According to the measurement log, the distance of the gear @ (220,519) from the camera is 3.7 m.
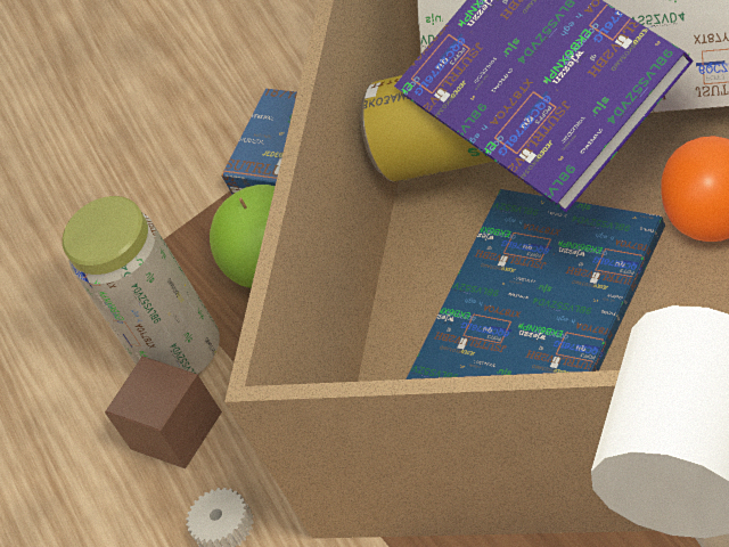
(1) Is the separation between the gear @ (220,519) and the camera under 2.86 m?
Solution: No
